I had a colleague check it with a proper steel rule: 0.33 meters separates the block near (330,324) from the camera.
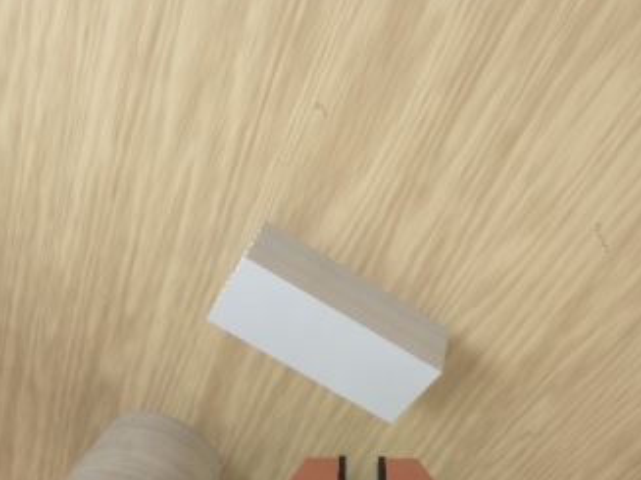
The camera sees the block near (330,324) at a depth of 0.33 meters.
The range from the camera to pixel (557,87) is 0.27 meters.
